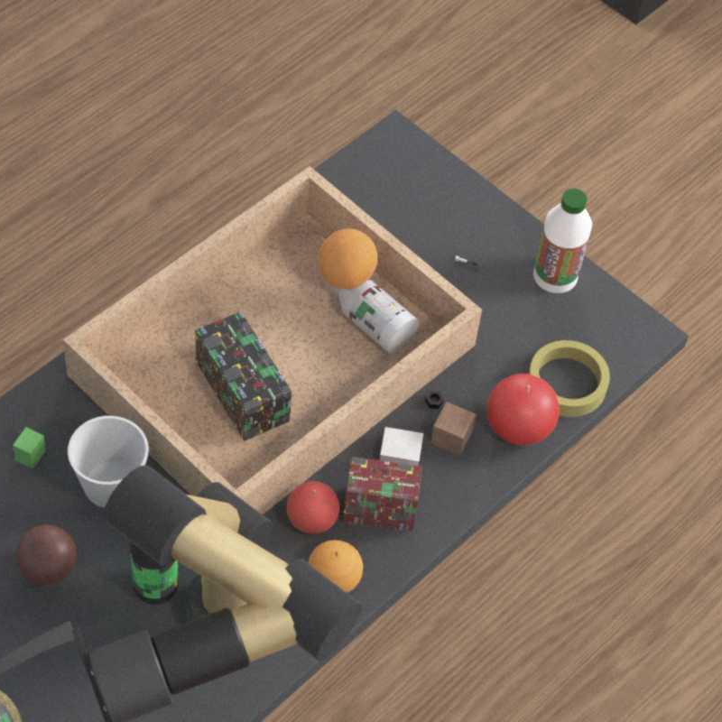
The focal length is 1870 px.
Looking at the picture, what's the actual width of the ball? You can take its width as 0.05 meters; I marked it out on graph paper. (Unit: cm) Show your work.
Real size ~ 5.0 cm (as stated)
So the width is 5.0 cm.
